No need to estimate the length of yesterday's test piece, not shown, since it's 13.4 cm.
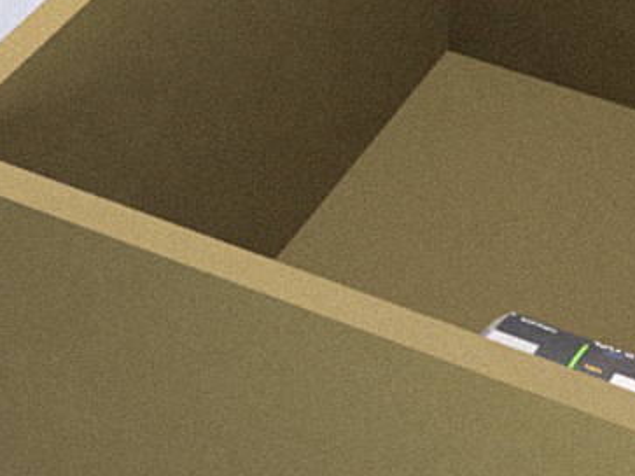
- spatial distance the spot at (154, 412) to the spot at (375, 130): 34.9 cm
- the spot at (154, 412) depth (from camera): 70 cm
